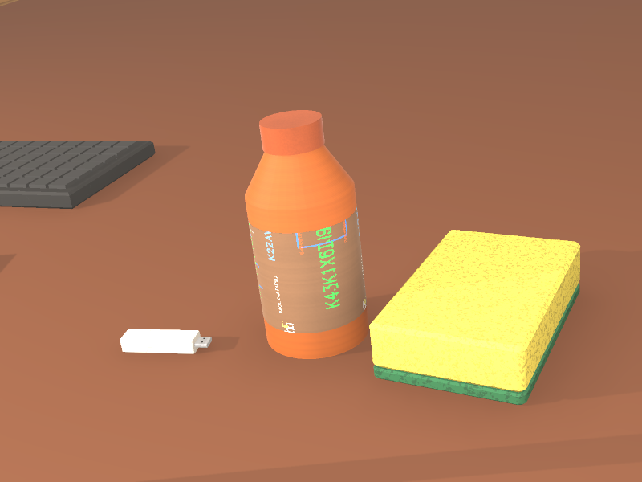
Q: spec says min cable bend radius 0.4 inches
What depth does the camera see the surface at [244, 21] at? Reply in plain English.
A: 55.7 inches or so.
